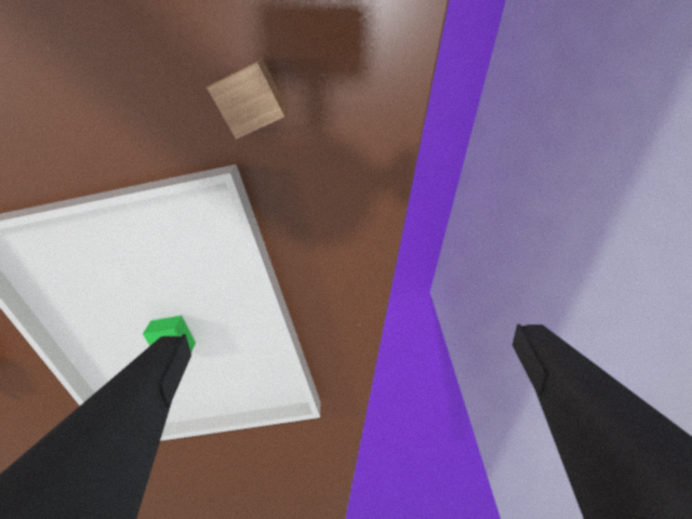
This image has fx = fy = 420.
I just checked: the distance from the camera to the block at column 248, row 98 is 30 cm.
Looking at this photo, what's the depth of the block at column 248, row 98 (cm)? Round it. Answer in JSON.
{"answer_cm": 30}
